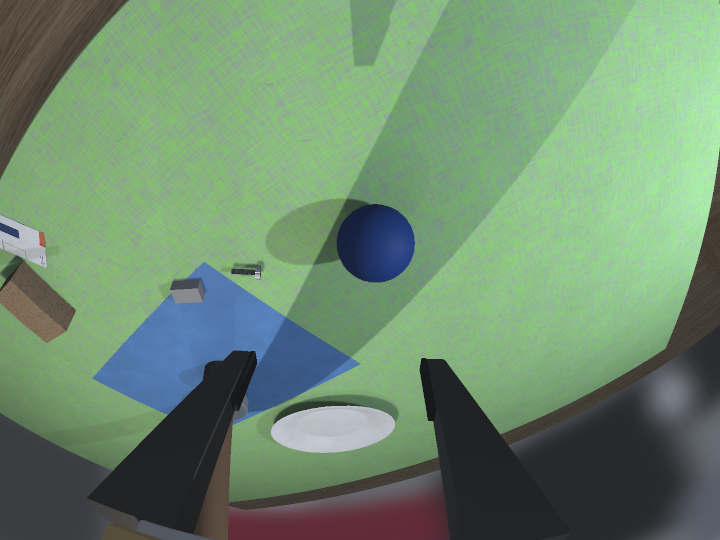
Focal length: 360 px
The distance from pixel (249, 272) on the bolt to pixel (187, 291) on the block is 73 millimetres.
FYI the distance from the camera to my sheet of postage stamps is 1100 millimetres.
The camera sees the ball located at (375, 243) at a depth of 272 millimetres.
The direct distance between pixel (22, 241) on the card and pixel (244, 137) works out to 297 millimetres.
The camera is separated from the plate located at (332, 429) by 626 millimetres.
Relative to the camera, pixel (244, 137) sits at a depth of 260 millimetres.
